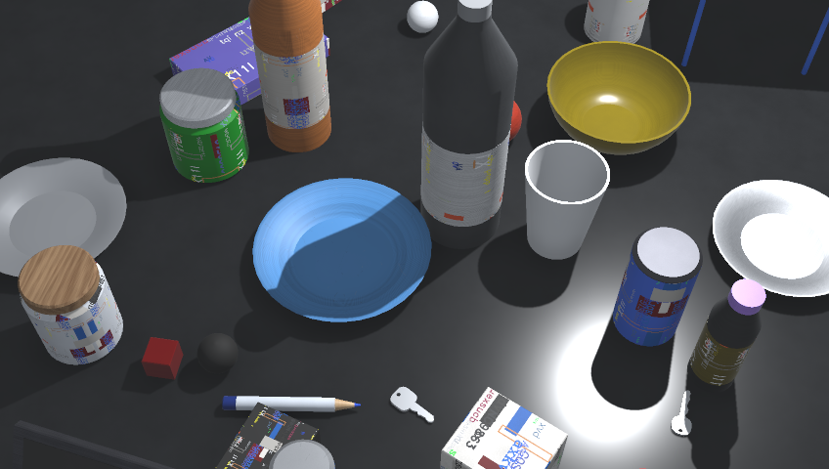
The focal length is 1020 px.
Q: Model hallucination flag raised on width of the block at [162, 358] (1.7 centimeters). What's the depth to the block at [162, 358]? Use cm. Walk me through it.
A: Real size ≈ 3.4 cm
Edges: (144, 355), (179, 360)
Apparent size = sqrt((179 - 144)^2 + (360 - 355)^2) = 35 px
Depth = focal length * real size / apparent size = 1020 * 3.4 / 35 = 99.1 cm
